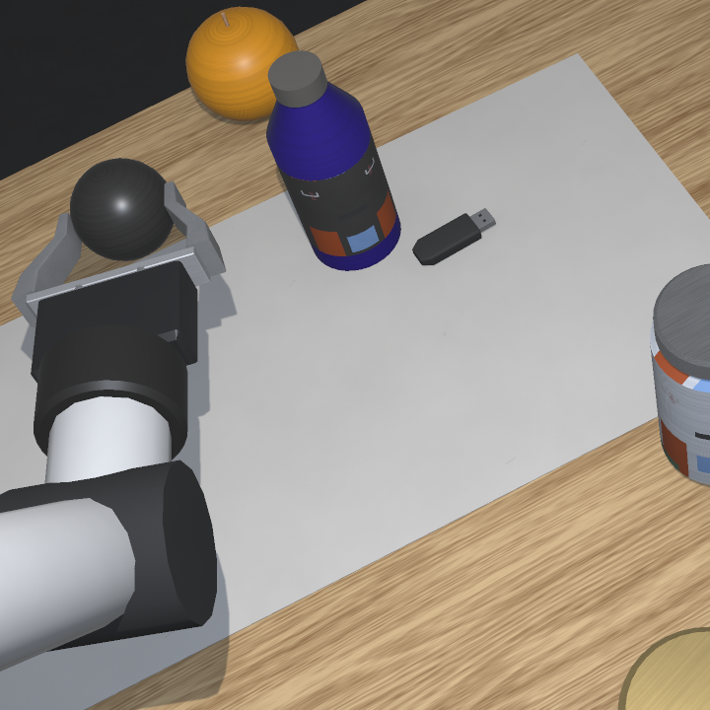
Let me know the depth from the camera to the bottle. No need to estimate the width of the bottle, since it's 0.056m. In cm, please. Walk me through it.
Physical size ≈ 5.6 cm (as stated)
Edges: (281, 175), (374, 144)
Size in pixels = √((374 − 281)² + (175 − 144)²) = 98 px
Focal length ≈ 1390 px
Depth = focal length × physical size / size in pixels = 1390 × 5.6 / 98 = 79.4 cm
